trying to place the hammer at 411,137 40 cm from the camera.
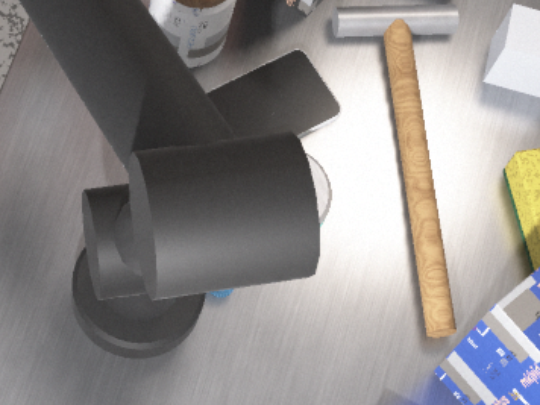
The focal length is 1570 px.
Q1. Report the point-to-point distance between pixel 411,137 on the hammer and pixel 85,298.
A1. ~32.1 cm

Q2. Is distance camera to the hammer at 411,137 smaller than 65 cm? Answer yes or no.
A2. No

